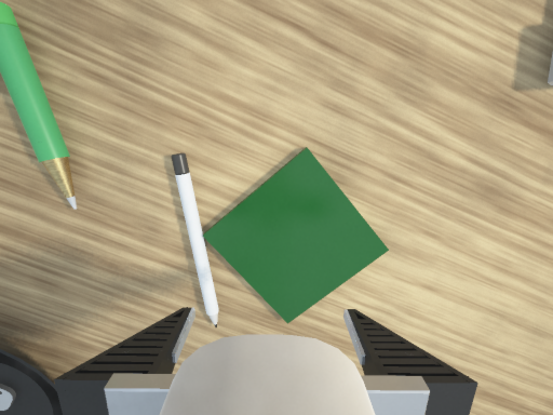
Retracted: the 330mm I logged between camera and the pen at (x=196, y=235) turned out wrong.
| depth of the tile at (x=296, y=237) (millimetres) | 208 |
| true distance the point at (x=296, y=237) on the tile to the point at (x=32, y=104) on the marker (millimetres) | 187 |
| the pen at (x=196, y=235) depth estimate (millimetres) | 204 |
